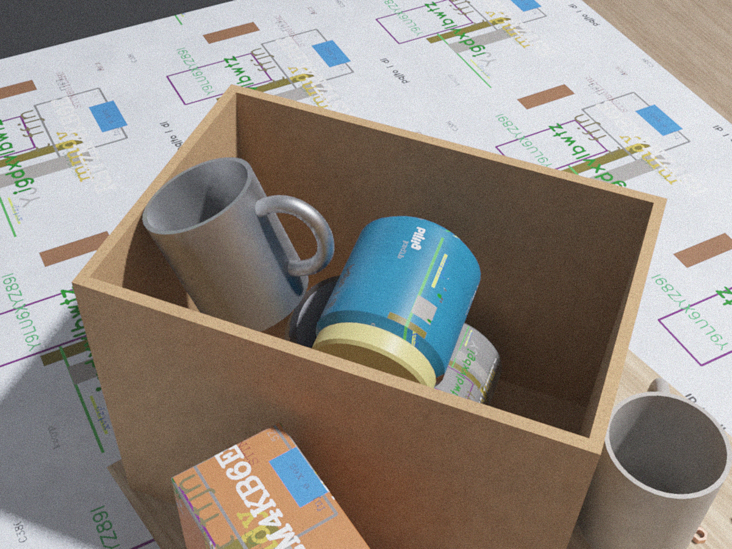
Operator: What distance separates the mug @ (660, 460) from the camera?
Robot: approximately 71.1 cm
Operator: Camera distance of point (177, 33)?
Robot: approximately 110.7 cm
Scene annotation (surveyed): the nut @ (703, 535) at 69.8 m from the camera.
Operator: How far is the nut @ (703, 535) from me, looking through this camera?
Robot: About 69.8 cm, going by the photo. Is 69.8 m a typo?
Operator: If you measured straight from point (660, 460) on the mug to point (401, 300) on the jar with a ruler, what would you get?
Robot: approximately 26.5 cm
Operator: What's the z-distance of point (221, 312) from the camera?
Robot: approximately 59.8 cm
